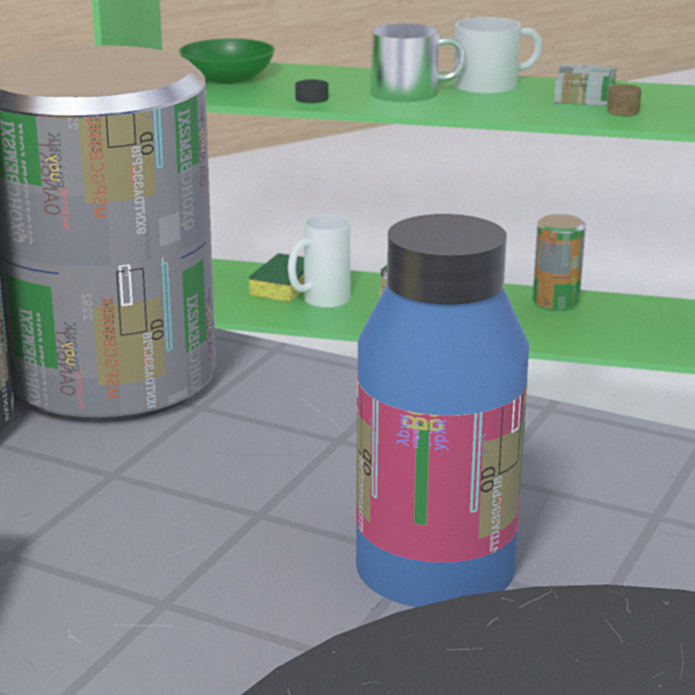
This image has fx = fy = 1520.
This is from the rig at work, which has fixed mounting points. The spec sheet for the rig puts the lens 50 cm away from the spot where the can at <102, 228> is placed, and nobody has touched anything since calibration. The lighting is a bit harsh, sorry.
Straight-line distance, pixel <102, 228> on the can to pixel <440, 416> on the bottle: 15.4 cm.
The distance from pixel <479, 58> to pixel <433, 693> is 181.8 cm.
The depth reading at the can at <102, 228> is 50 cm.
